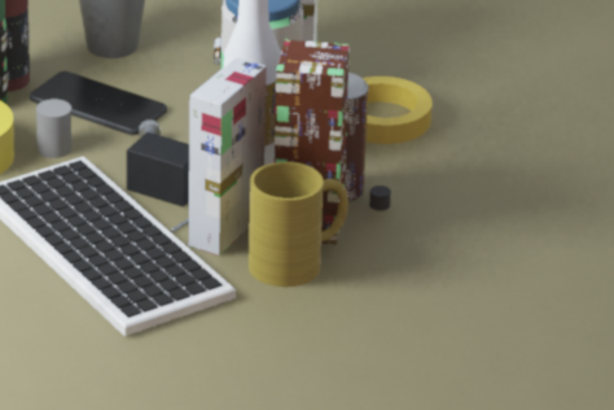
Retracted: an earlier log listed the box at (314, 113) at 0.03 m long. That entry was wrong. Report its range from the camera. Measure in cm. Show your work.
Real span ≈ 12.6 cm
Endpoints: (309, 165), (313, 42)
Span in the image = sqrt((313 - 309)^2 + (165 - 42)^2) = 123 px
Focal length ≈ 3100 px
Depth = focal length * real span / span in the image = 3100 * 12.6 / 123 = 317.6 cm
